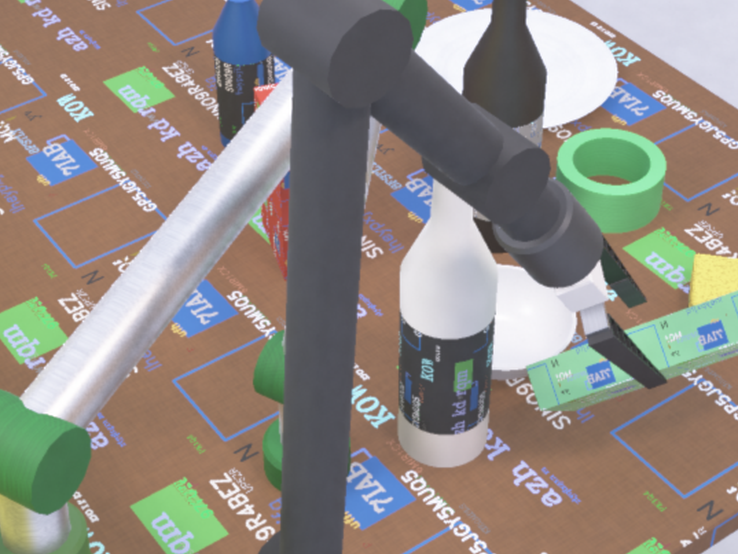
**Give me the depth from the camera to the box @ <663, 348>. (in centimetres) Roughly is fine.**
~120 cm

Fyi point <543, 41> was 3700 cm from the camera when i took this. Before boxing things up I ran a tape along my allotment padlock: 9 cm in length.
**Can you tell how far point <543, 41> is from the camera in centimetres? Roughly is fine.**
About 178 cm, going by the photo. Is 3700 cm a typo?

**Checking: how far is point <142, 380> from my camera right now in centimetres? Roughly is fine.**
~140 cm

